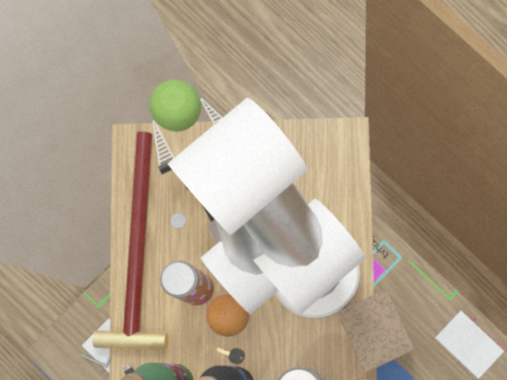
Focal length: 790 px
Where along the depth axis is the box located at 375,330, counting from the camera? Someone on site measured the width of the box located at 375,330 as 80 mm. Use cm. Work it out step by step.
Physical size = 8.0 cm (from the question)
Edges: (350, 342), (400, 319)
Size in the image = √((400 − 350)² + (342 − 319)²) = 55 px
Distance = focal length × physical size ÷ size in the image = 790 × 8.0 ÷ 55 = 114.9 cm
